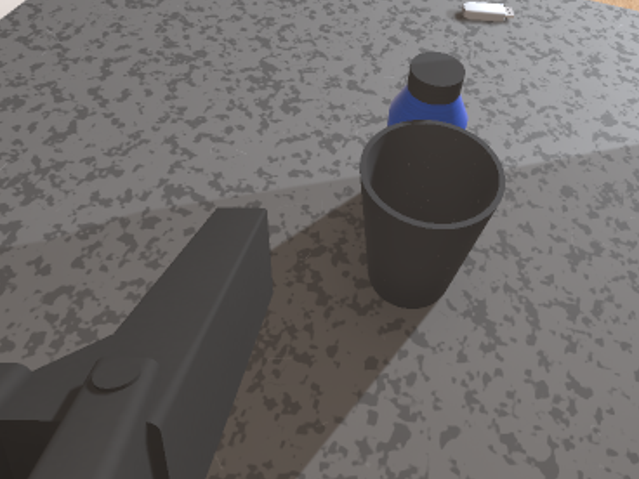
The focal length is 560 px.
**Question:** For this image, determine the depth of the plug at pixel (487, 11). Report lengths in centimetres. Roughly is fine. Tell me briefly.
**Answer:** Close to 49 centimeters.

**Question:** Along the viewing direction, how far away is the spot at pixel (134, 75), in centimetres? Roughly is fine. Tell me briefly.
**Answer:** It's about 44 centimeters away.

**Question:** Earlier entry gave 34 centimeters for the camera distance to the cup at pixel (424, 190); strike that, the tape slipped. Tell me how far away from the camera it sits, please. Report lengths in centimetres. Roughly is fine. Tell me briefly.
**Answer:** Its depth is about 32 centimeters.

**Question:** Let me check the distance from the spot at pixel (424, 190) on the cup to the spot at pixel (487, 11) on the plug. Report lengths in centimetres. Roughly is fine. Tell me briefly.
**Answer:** About 27 centimeters, straight-line.

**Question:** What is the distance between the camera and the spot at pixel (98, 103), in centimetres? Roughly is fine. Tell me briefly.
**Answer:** The depth is 42 centimeters.

